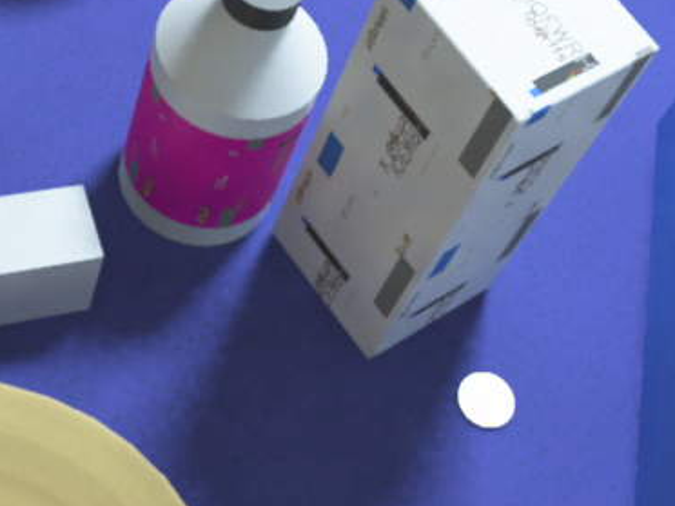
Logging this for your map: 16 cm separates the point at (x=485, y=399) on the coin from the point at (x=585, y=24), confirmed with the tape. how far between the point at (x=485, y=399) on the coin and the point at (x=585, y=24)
16 cm
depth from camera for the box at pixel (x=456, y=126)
43.2 cm
